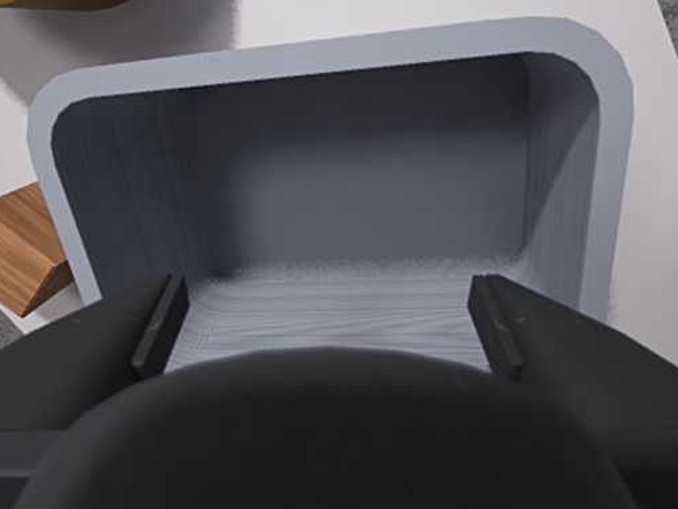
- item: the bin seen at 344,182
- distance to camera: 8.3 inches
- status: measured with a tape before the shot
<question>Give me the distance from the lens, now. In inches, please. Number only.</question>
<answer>8.3</answer>
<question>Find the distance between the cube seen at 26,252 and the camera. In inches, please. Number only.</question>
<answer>8.1</answer>
